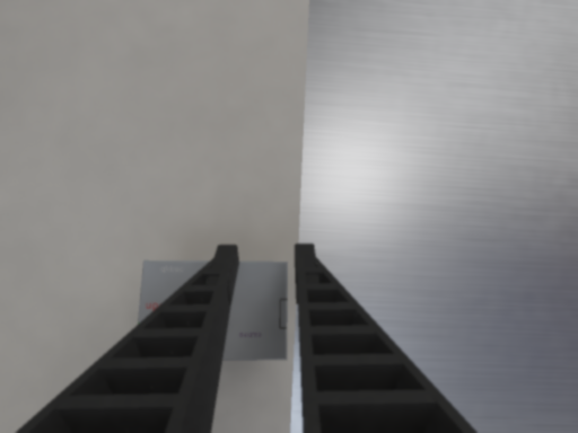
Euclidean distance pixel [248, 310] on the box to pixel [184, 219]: 0.094 m
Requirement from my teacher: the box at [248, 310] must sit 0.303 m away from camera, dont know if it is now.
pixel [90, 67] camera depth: 0.226 m
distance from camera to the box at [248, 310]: 0.143 m
